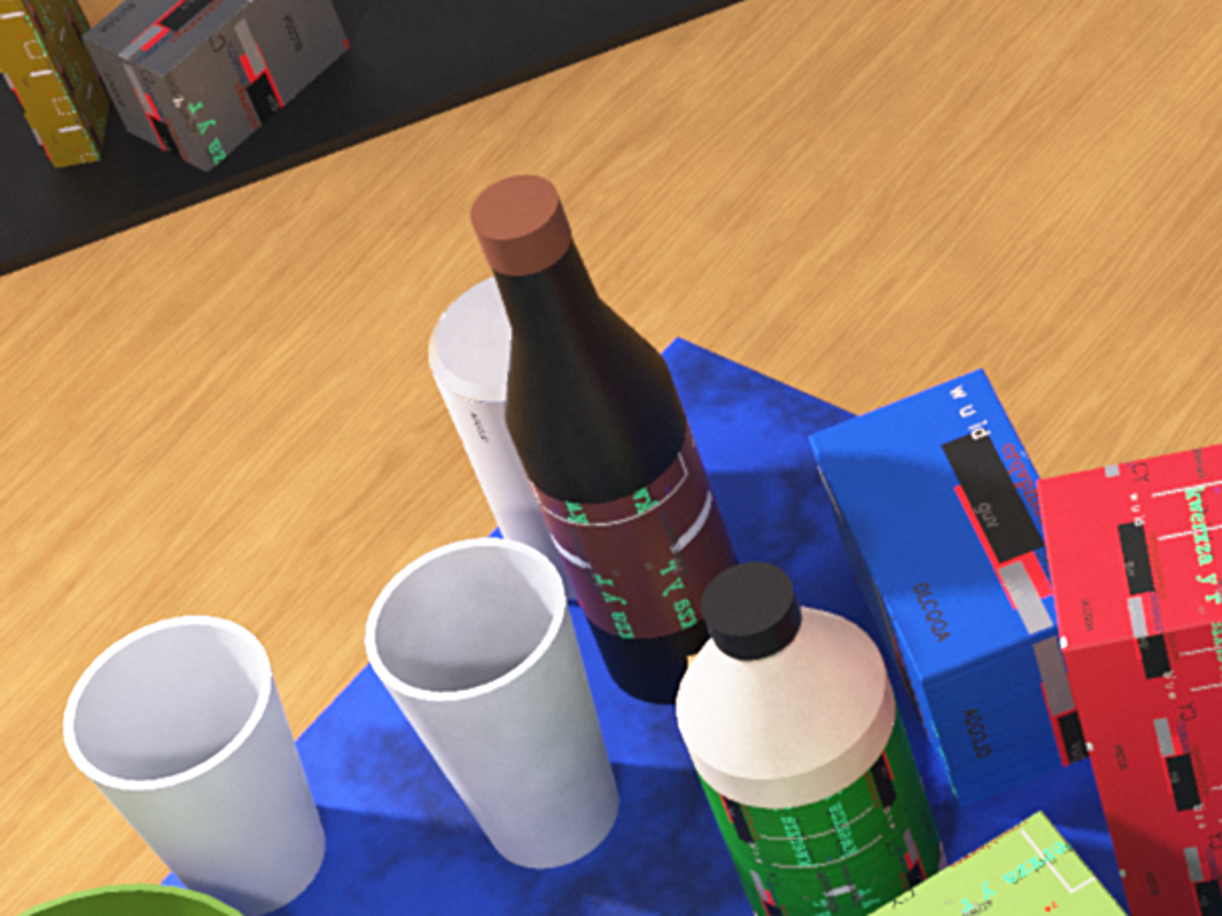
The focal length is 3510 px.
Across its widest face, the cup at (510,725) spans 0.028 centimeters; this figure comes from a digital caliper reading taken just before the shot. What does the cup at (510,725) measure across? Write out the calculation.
0.028 centimeters can't be right, so I'll go by the picture.
Distance from the camera ≈ 120.5 cm
Opposite edges: (431, 754), (580, 654)
Size in pixels = sqrt((580 - 431)^2 + (754 - 654)^2) = 179 px
Physical size = distance from the camera * size in pixels / focal length = 120.5 * 179 / 3510 = 6.1 cm
